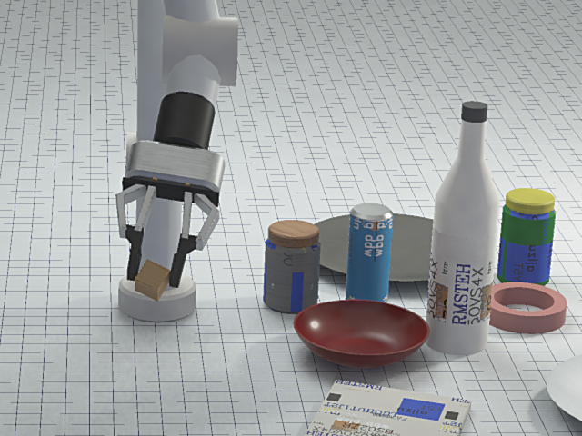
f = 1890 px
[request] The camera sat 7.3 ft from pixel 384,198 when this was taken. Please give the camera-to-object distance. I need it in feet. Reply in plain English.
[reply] That's given as 7.3 ft.
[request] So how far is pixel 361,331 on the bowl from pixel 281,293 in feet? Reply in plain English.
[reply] 0.3 ft
